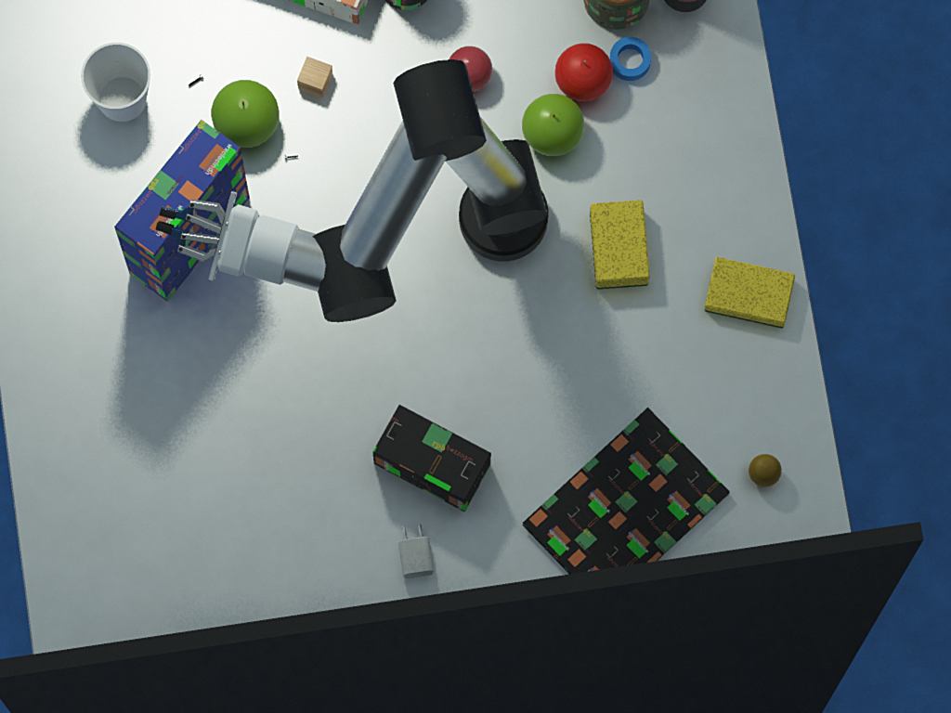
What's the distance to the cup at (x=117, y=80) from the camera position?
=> Maybe 4.87 m.
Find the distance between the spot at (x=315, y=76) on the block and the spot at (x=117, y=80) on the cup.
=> 0.25 m or so.
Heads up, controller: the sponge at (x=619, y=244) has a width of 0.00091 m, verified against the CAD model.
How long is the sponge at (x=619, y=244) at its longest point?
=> About 0.11 m.
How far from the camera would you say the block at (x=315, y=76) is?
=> The camera is 4.84 m from the block at (x=315, y=76).
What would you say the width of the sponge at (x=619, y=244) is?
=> I think there's been a mix-up: it looks like 0.06 m, not 0.00091 m.
